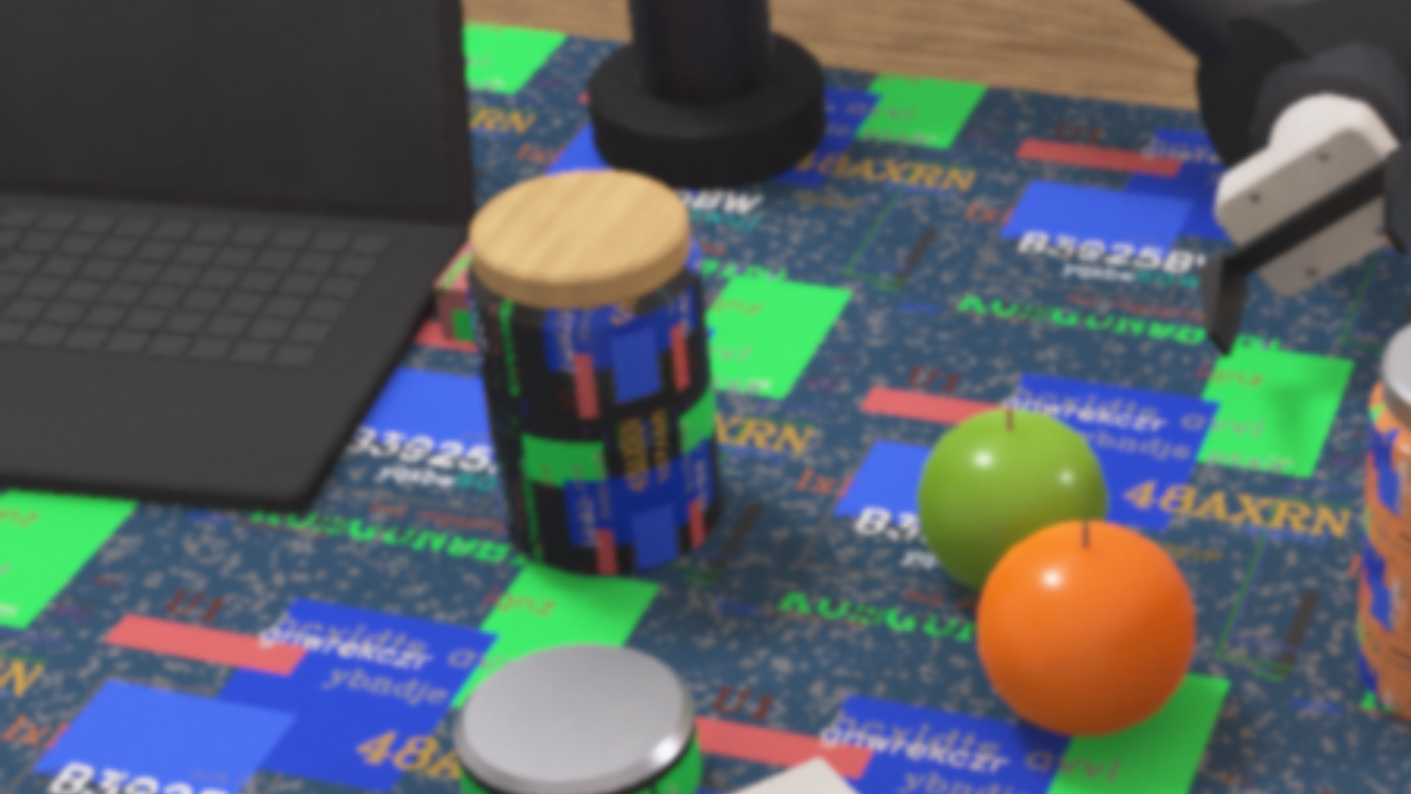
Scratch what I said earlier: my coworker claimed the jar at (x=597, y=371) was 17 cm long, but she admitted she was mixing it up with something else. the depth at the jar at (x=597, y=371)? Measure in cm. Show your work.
Real size ~ 15.5 cm
Opposite edges: (573, 175), (617, 574)
Size in pixels = sqrt((617 - 573)**2 + (574 - 175)**2) = 401 px
Focal length ~ 3040 px
Depth = focal length * real size / size in pixels = 3040 * 15.5 / 401 = 117.5 cm
